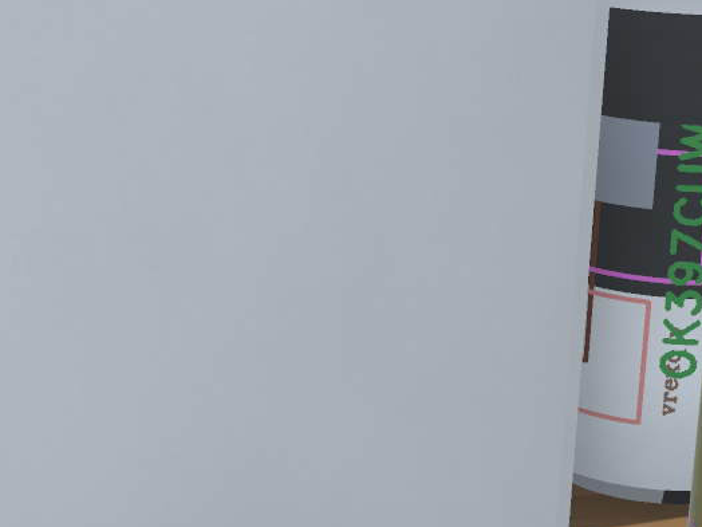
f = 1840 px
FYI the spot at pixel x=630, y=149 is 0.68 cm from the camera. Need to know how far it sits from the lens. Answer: That 0.68 cm doesn't fit this picture. I'd estimate 44.7 cm.
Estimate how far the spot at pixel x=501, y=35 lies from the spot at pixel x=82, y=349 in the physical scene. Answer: I'd say 6.8 cm.
